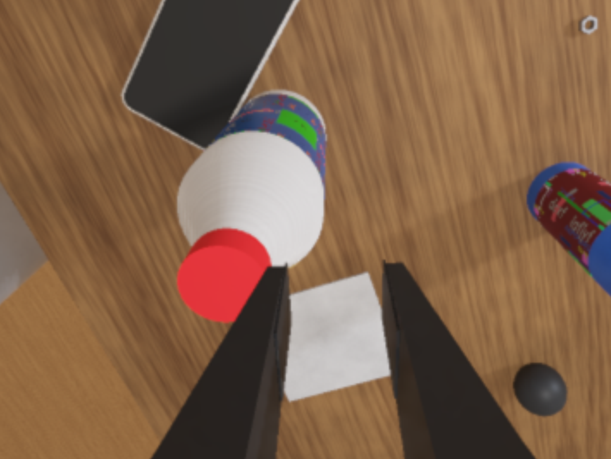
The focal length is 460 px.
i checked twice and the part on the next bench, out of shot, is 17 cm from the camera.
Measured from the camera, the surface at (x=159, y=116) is 31.7 cm away.
